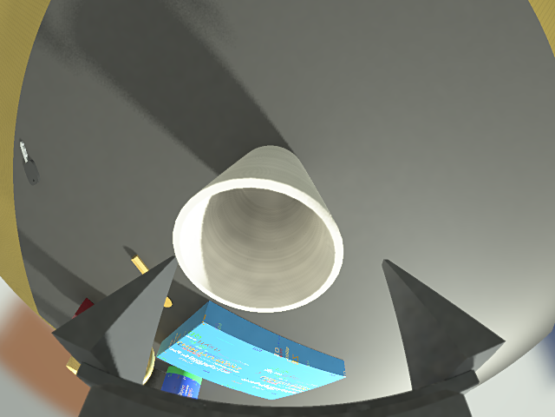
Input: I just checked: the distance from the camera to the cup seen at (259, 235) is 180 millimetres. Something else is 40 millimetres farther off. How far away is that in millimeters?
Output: 220 millimetres
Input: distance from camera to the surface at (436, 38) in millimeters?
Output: 129 millimetres
